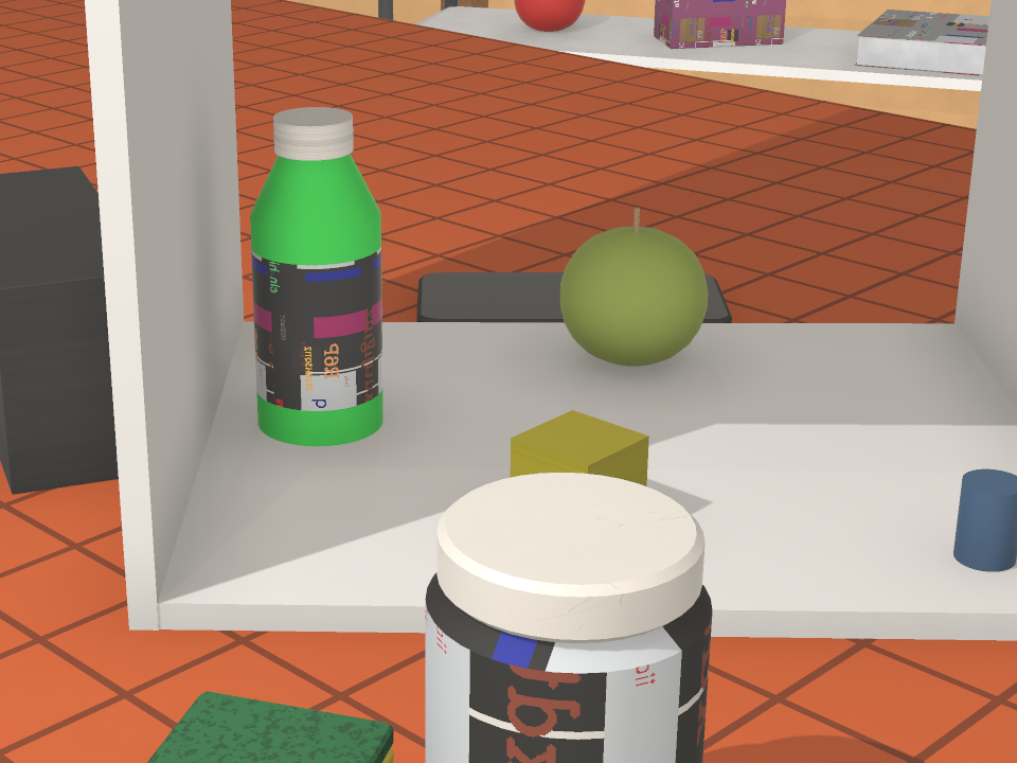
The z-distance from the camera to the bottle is 27.1 inches.
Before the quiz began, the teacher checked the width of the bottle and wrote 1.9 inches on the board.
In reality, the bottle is 1.9 inches wide.
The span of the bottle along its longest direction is 5 inches.
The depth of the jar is 16 inches.
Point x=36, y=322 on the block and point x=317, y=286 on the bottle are 4.1 inches apart.
